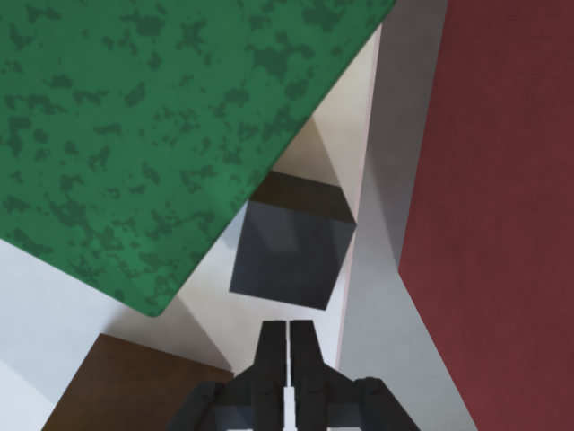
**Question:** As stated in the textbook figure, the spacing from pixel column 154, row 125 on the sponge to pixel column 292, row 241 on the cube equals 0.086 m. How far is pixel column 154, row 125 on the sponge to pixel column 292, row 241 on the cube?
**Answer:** The direct distance between pixel column 154, row 125 on the sponge and pixel column 292, row 241 on the cube works out to 0.086 m.

